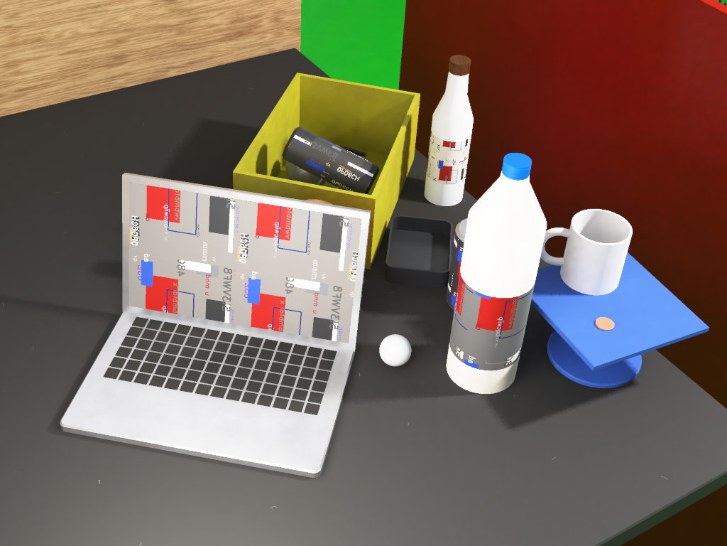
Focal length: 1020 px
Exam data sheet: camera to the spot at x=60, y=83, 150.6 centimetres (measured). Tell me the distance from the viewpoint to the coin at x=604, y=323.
107.2 centimetres.
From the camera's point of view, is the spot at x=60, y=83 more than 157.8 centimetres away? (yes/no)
no
